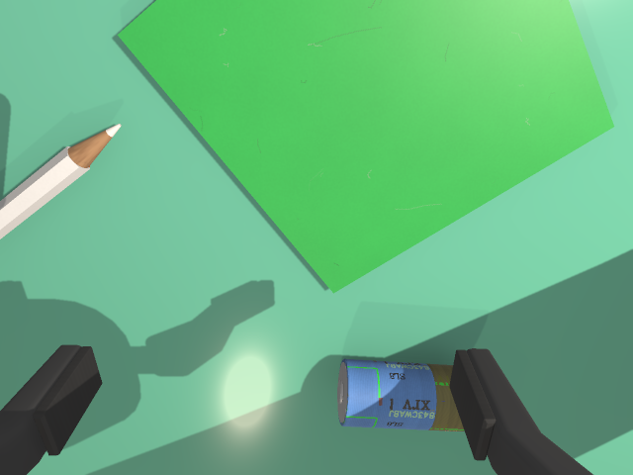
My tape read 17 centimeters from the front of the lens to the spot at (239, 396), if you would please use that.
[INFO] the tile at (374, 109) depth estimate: 11.7 centimeters.
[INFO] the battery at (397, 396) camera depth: 14.6 centimeters.
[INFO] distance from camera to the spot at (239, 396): 17 centimeters.
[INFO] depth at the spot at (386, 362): 15.6 centimeters.
